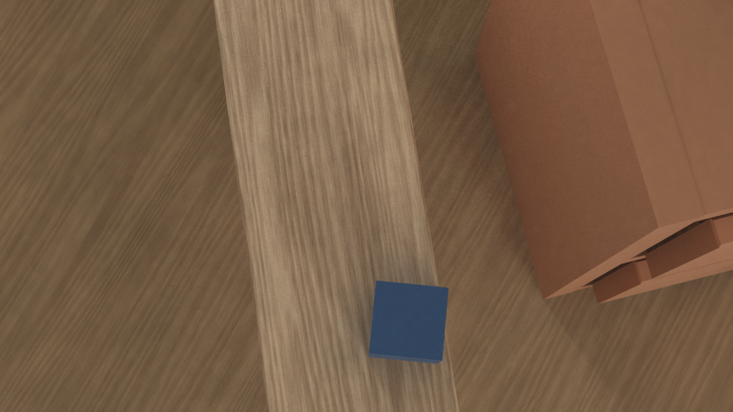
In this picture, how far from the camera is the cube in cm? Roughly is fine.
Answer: Estimated at 46 cm.
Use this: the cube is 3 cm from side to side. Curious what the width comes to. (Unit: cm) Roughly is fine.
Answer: 3 cm wide.
